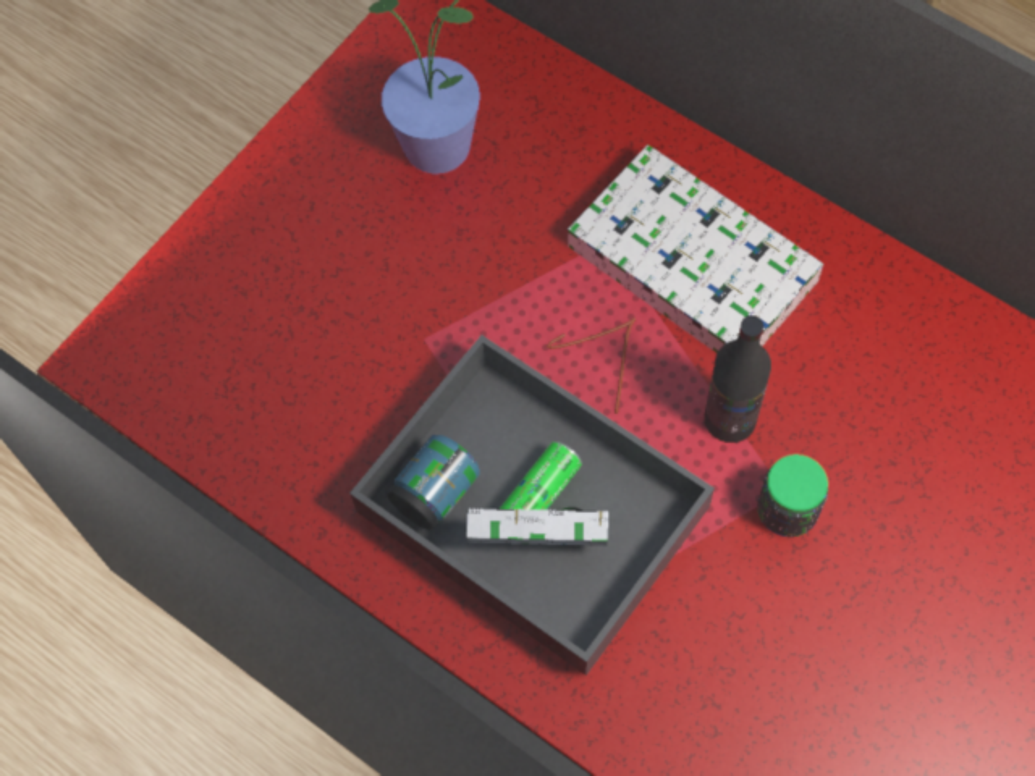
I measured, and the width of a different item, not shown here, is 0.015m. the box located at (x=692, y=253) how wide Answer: 0.2m
